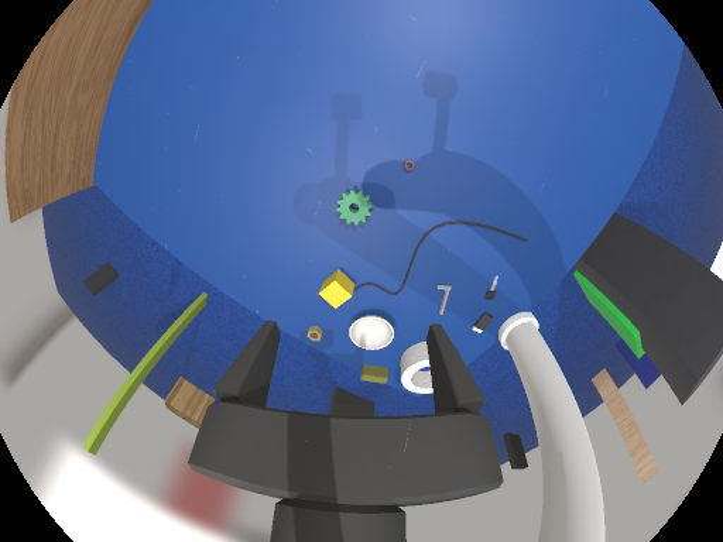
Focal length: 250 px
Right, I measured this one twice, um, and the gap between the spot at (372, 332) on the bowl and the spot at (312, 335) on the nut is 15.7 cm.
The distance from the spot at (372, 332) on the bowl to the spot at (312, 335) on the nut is 15.7 cm.
